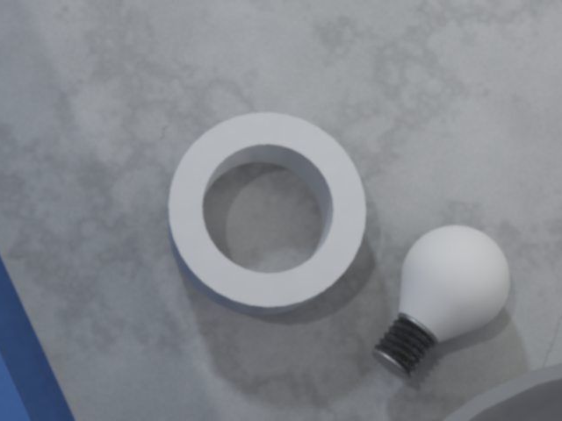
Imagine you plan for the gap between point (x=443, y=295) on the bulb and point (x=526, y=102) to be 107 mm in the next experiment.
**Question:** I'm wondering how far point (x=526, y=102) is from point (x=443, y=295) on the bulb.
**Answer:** about 68 mm

